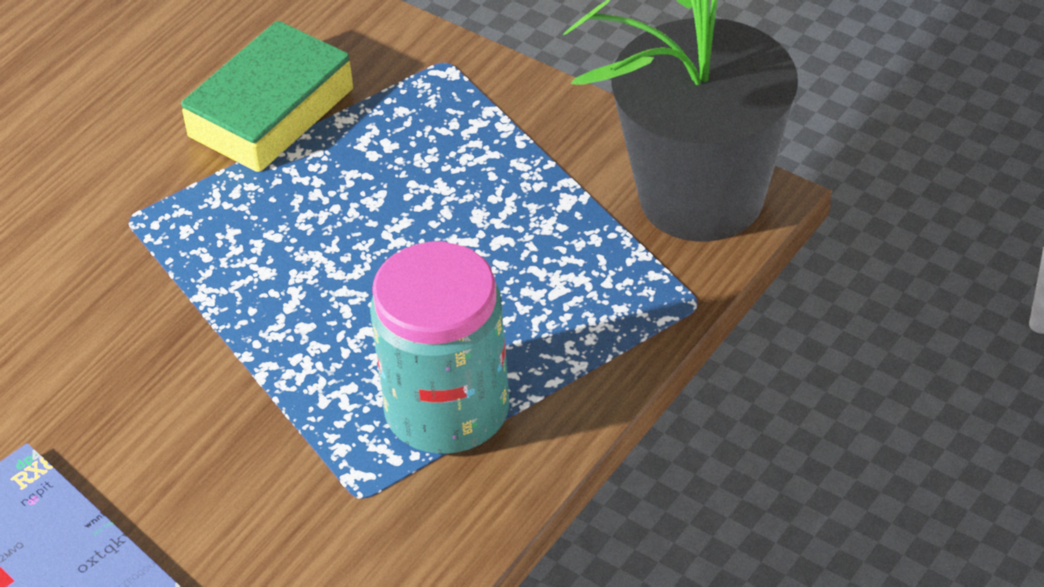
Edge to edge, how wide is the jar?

0.08 meters.

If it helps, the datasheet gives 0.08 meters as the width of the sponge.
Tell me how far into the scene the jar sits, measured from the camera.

1.38 meters.

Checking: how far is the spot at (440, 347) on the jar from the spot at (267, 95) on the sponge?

0.35 meters.

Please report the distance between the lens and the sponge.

1.65 meters.

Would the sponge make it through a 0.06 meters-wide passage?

No.

